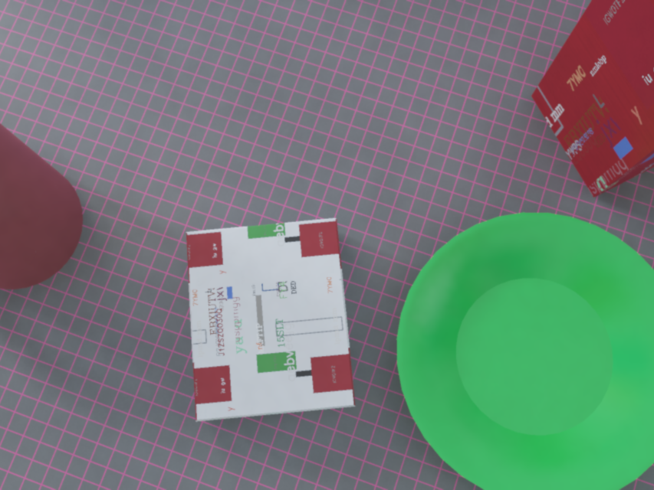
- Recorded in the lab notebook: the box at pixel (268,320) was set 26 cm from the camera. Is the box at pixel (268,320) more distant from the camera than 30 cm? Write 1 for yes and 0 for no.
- 0
